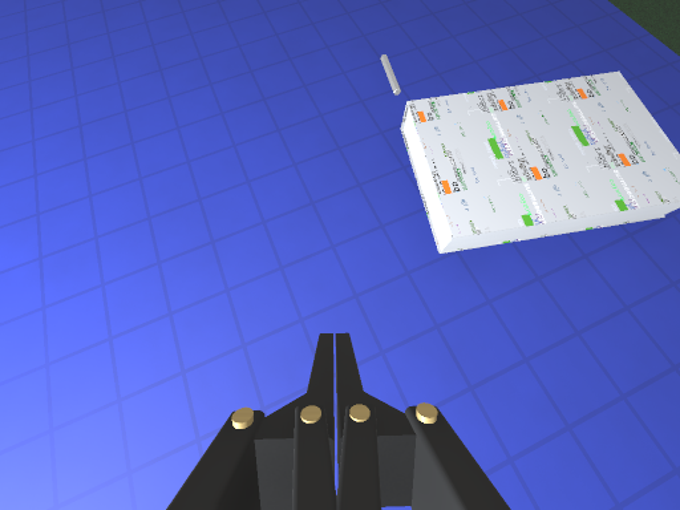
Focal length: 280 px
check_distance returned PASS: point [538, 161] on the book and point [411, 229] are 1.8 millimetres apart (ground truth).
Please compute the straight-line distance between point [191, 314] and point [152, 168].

approximately 159 millimetres

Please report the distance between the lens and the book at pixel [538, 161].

approximately 234 millimetres

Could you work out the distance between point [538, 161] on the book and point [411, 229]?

Roughly 116 millimetres. The 1.8 millimetres figure must have the wrong number or unit.

